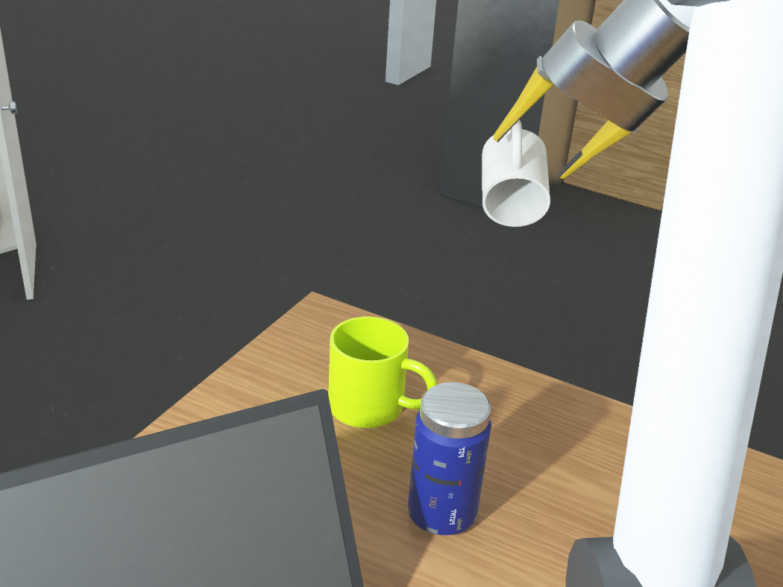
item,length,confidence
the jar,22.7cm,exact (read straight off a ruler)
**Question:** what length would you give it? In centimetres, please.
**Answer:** 22.7 centimetres

